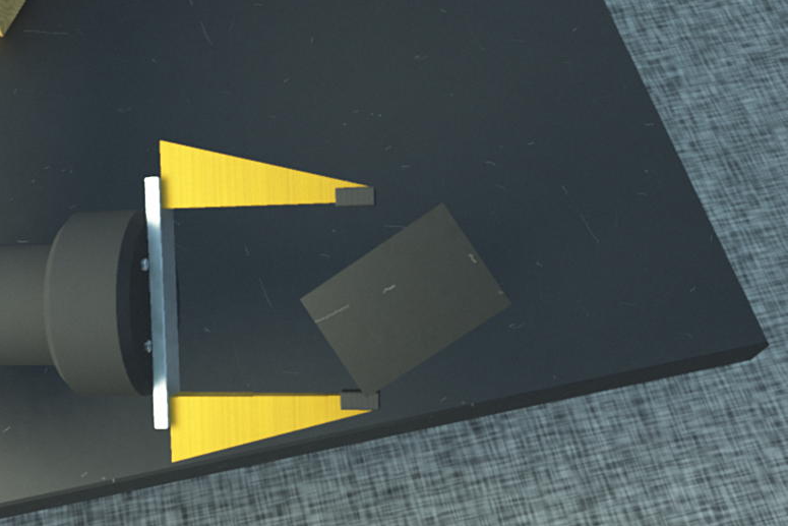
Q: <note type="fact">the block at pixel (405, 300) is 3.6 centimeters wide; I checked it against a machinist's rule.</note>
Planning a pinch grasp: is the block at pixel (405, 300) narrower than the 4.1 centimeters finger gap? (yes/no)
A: Yes
